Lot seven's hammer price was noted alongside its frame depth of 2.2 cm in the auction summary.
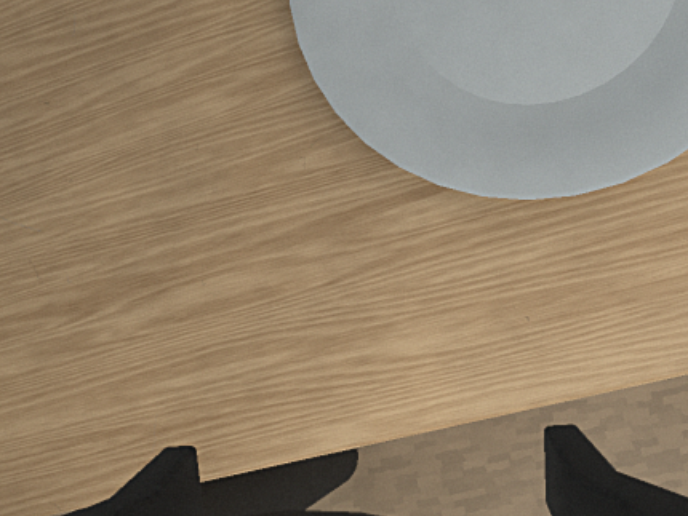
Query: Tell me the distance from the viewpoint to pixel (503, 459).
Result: Maybe 91.6 cm.
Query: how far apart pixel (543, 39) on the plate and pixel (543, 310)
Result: They're about 13.1 cm apart.
